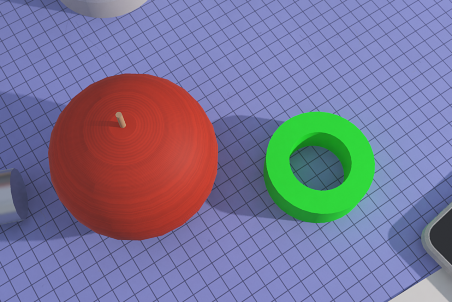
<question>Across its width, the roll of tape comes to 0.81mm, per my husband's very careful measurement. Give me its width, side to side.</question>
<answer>0.81mm can't be right. It looks like about 55mm.</answer>
